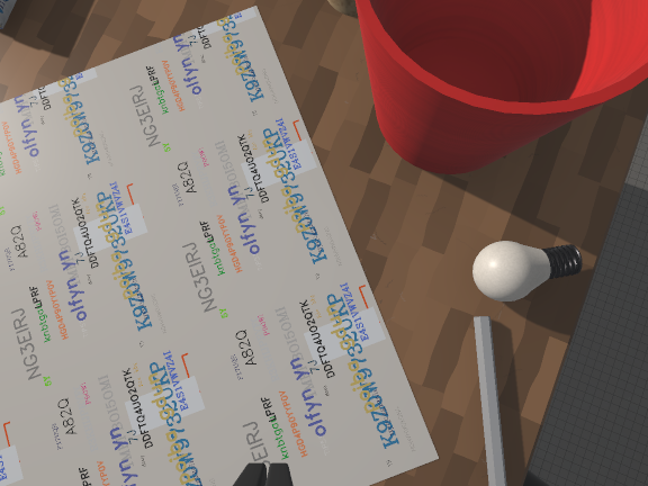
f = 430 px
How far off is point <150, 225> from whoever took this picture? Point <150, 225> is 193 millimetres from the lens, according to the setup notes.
193 millimetres.
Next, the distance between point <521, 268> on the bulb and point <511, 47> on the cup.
98 millimetres.
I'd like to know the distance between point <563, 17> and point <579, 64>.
22 millimetres.
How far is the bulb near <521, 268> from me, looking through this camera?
160 millimetres.
